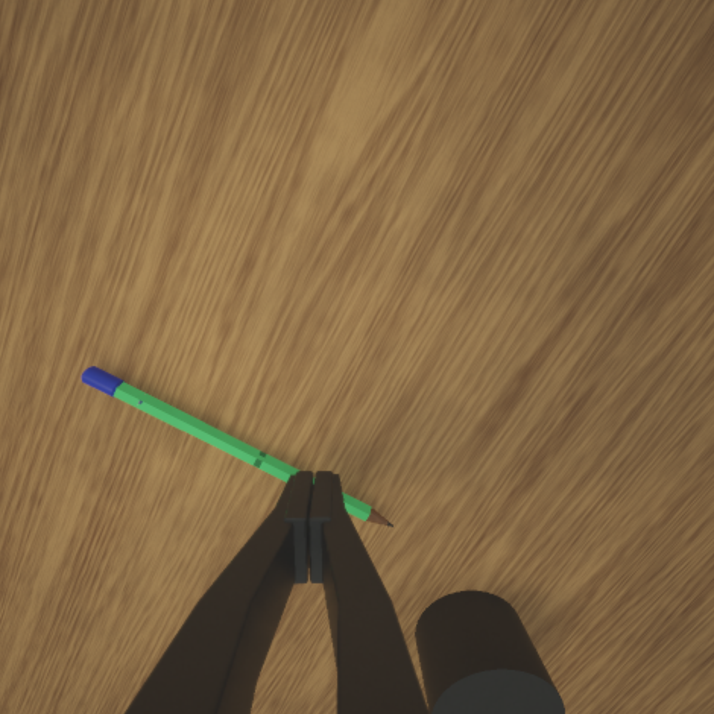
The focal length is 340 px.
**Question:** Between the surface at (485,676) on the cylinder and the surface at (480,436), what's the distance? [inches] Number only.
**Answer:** 3.6

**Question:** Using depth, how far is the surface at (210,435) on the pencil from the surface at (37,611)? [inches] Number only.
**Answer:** 5.6

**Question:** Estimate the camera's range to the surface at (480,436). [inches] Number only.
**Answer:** 5.6

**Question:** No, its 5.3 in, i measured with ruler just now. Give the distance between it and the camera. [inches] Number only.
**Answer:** 5.3

